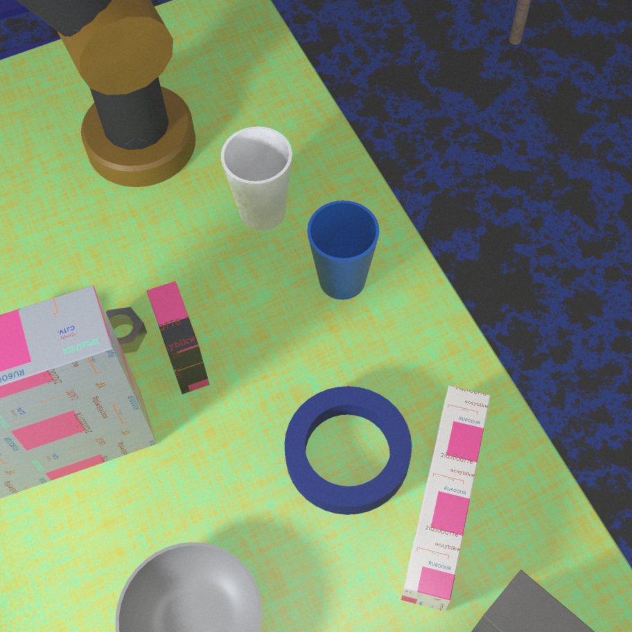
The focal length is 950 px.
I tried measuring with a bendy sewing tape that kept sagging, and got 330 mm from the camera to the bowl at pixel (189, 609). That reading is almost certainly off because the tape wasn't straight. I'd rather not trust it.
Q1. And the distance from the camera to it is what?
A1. 795 mm.

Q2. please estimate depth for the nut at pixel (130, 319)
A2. 912 mm.

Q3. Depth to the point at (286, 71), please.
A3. 1076 mm.

